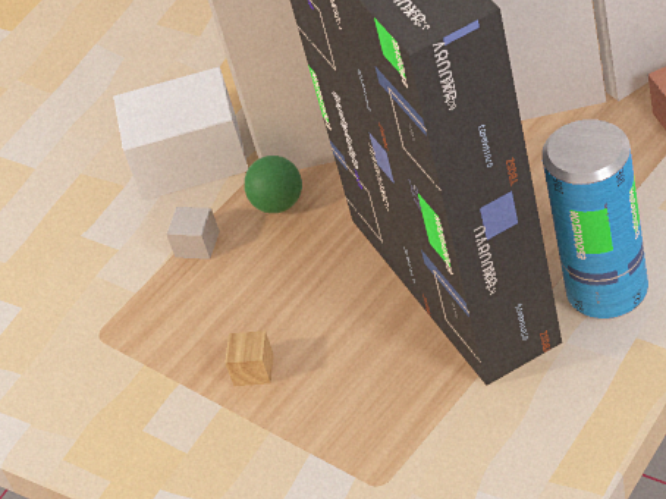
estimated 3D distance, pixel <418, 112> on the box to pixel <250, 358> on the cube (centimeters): 25.9
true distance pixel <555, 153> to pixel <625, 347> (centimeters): 14.4
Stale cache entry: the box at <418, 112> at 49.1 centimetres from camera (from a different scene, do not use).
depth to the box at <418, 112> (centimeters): 116.1
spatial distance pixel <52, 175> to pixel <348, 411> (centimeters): 32.8
